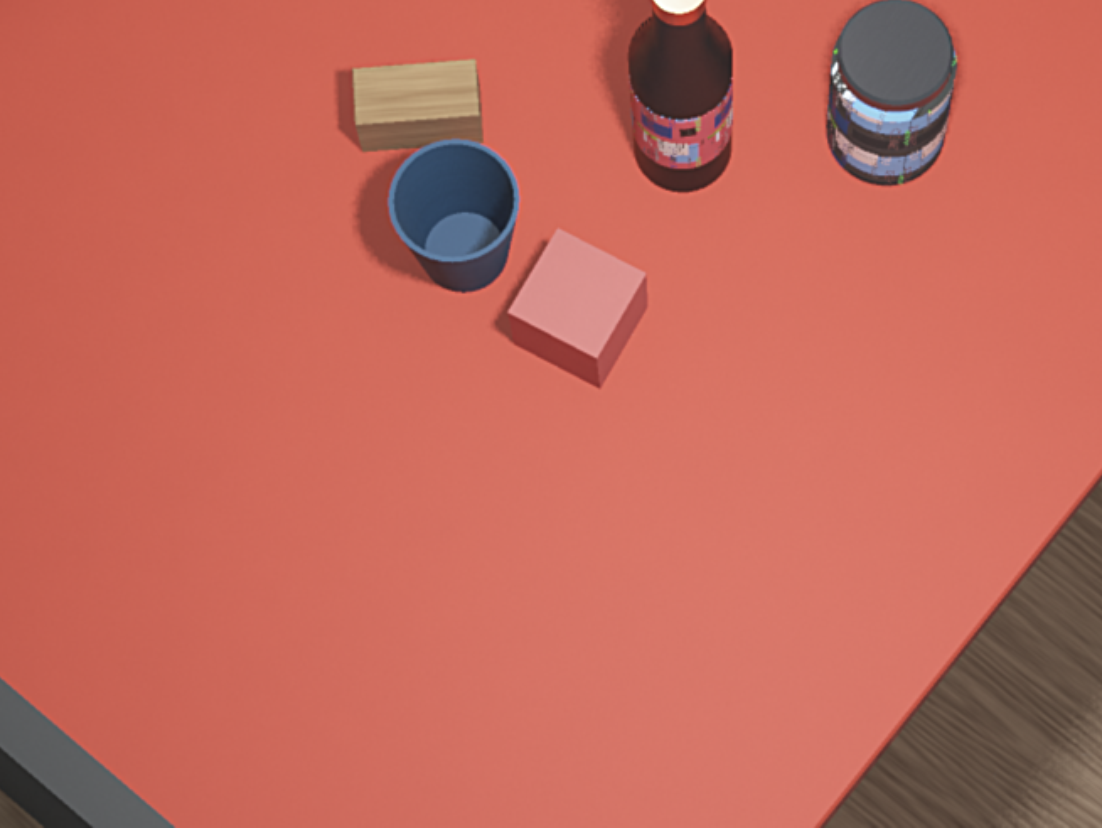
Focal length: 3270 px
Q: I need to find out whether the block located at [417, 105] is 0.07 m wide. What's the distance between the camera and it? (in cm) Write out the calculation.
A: True span ≈ 5.0 cm
Edge pixels: (414, 65), (421, 147)
Span in pixels = √((421 - 414)² + (147 - 65)²) = 82 px
Depth = focal length · true span / span in pixels = 3270 · 5.0 / 82 = 199.4 cm
